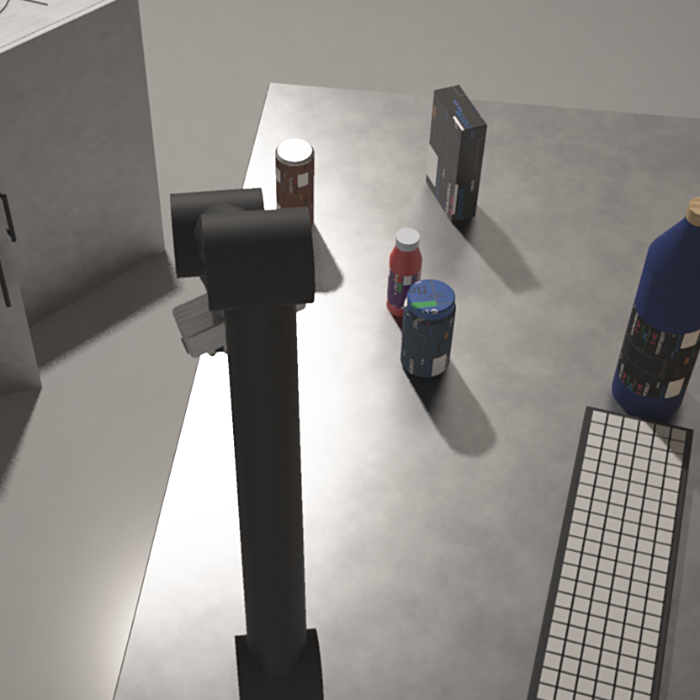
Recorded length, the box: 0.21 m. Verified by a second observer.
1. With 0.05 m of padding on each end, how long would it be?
0.31 m.
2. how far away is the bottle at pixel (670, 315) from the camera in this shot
~1.7 m.
